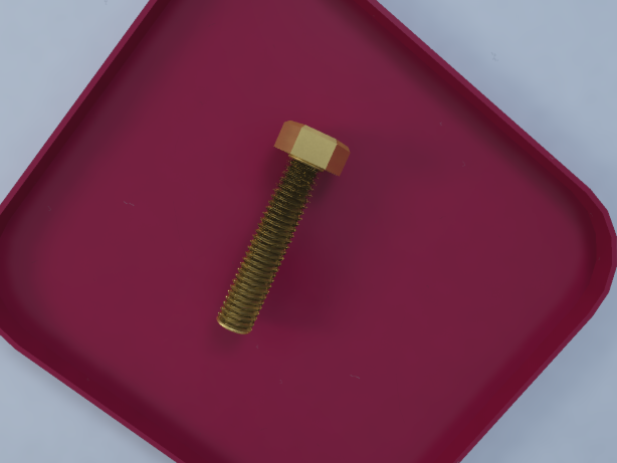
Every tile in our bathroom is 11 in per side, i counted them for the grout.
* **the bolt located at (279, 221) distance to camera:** 7.6 in
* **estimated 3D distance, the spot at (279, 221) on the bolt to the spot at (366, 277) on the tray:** 2 in
